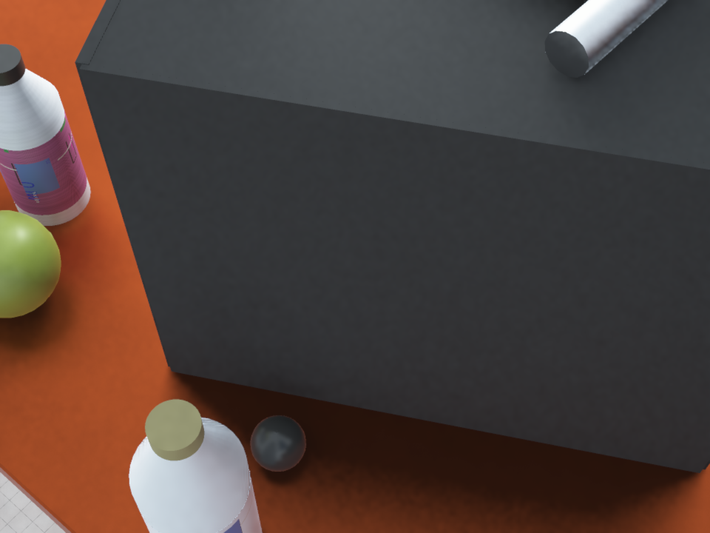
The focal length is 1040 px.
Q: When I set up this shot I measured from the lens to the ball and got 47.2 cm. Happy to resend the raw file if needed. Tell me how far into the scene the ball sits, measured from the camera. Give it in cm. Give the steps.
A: Distance = 47.2 cm (given)
So the depth is 47.2 cm.
